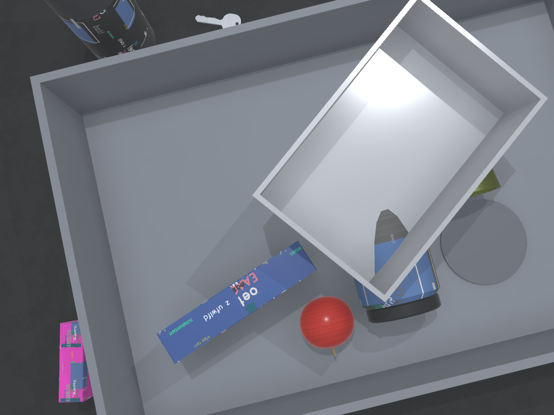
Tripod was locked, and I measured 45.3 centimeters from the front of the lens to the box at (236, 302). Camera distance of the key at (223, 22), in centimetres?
56 centimeters
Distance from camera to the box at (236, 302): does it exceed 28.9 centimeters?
yes
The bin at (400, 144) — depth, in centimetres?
46.5 centimeters
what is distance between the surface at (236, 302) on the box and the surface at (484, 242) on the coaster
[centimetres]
23.2 centimeters
